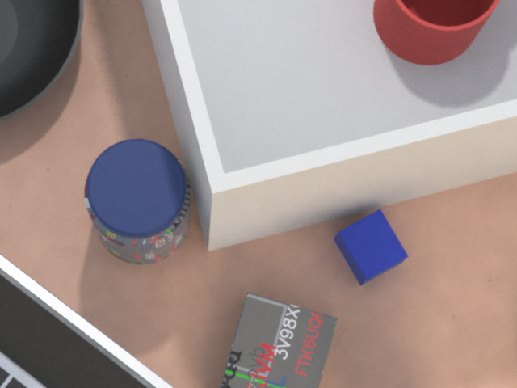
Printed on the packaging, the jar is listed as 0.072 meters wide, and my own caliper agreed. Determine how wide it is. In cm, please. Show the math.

Physical size = 7.2 cm (as stated)
Answer: 7.2 cm
